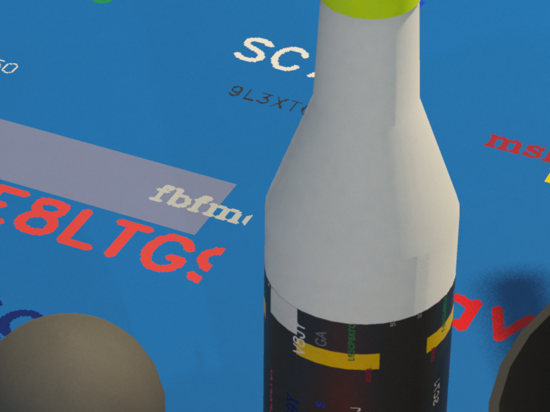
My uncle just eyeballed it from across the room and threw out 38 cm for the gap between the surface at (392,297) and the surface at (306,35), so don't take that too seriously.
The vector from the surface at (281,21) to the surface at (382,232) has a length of 39 cm.
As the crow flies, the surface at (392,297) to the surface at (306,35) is 37.3 cm.
